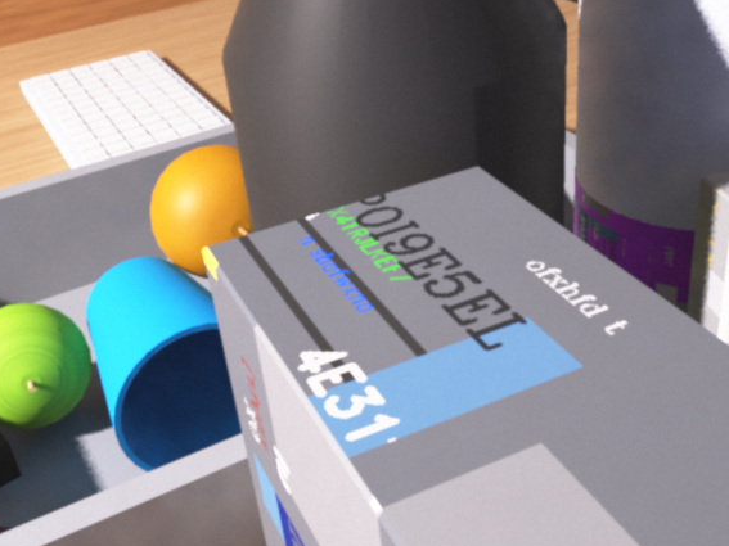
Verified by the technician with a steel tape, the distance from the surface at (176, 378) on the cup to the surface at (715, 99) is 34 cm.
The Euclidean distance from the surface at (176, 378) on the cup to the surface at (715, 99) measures 34 cm.
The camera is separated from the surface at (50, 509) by 47.7 cm.
